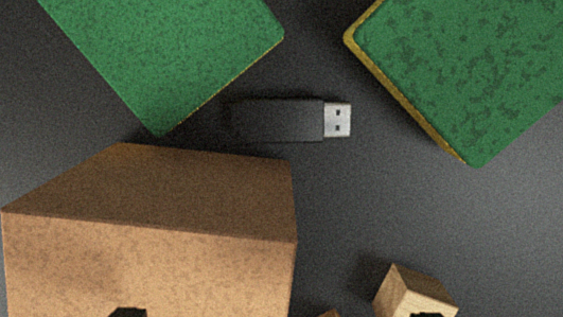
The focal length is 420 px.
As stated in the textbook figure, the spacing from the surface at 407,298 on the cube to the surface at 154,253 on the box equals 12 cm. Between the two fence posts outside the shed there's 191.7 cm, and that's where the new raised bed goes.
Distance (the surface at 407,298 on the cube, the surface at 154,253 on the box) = 12 cm.
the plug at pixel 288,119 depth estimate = 17.8 cm.
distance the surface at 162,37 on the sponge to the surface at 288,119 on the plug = 5.9 cm.
